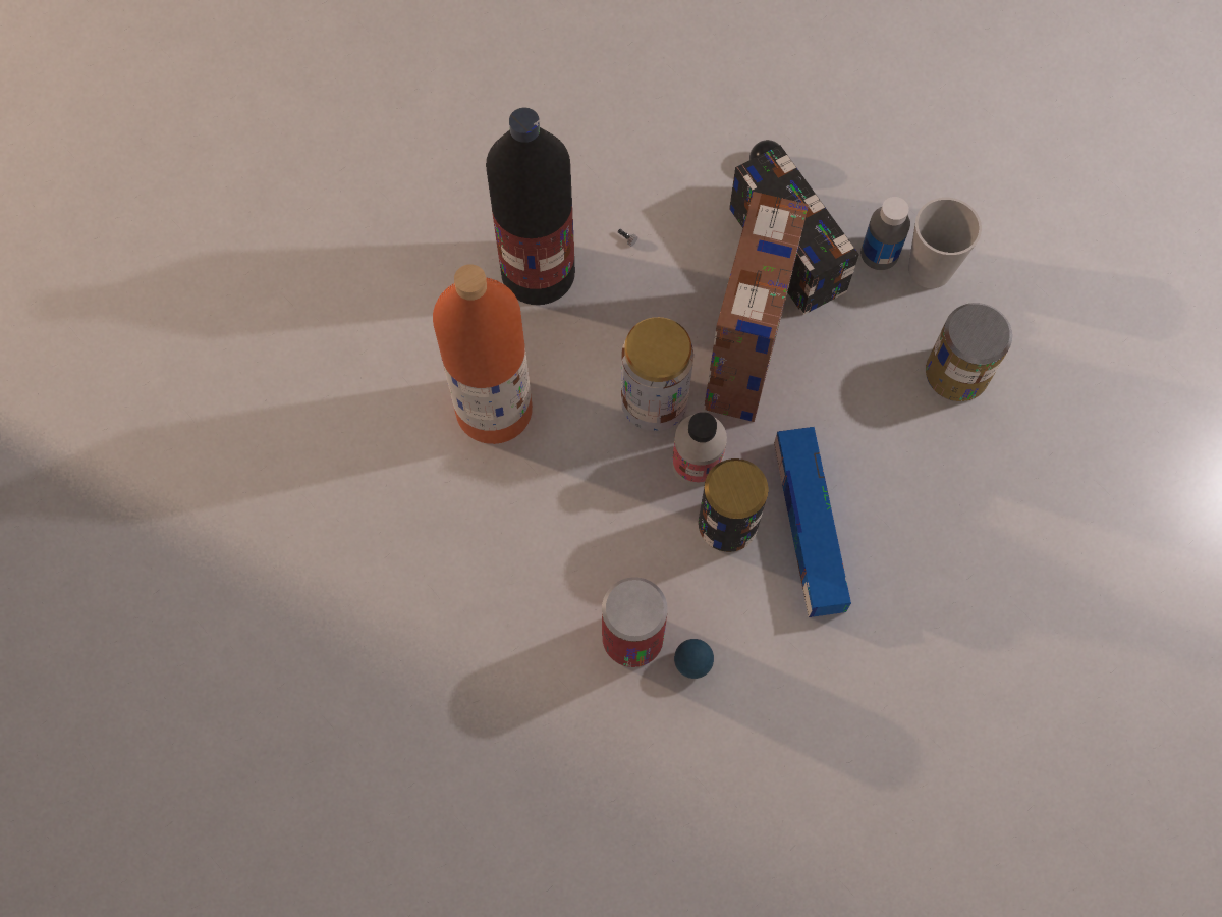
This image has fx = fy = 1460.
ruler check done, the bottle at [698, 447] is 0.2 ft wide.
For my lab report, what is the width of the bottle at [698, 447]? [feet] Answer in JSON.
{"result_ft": 0.2}
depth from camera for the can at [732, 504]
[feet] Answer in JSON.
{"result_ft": 5.6}
